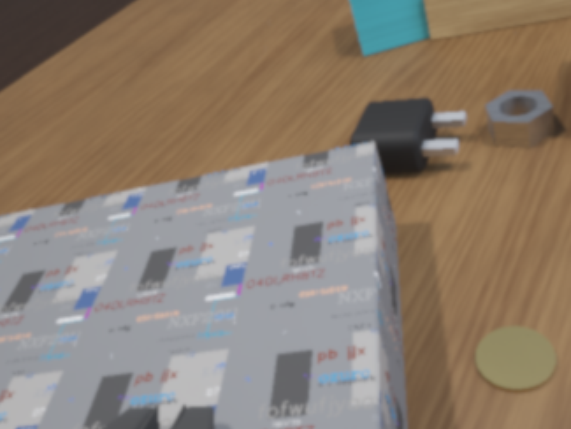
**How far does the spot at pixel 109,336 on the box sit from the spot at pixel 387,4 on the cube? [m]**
0.264 meters

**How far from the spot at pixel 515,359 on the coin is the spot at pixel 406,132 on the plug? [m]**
0.113 meters

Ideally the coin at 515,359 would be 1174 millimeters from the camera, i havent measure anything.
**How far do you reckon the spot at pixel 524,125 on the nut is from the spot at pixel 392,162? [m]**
0.058 meters

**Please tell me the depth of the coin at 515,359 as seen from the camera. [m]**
0.192 meters

